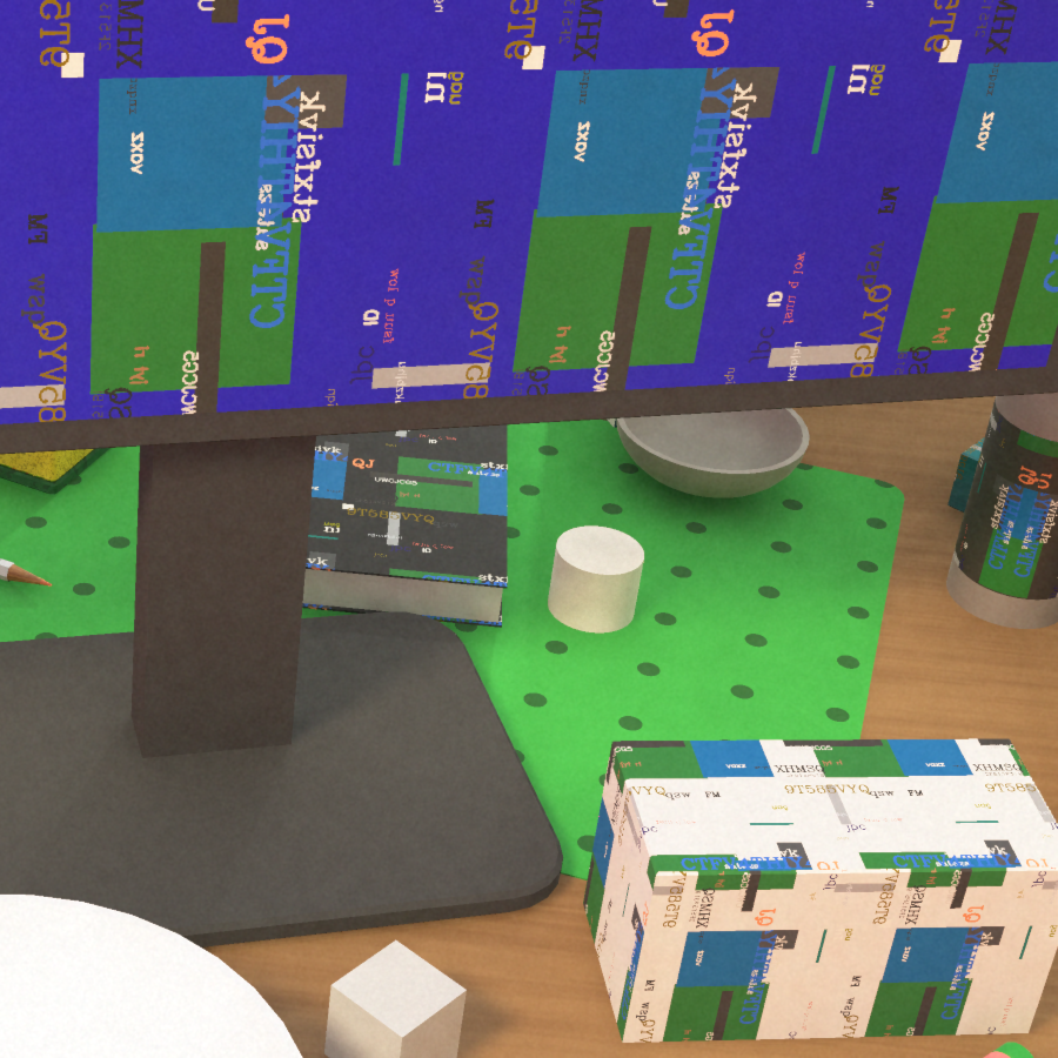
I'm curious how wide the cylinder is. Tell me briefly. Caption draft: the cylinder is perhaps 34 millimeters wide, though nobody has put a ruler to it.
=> The width of the cylinder is 35 millimeters.
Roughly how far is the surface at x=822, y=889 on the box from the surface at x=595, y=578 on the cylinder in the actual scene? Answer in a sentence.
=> Taking depth into account, the surface at x=822, y=889 on the box and the surface at x=595, y=578 on the cylinder are 231 millimeters apart.
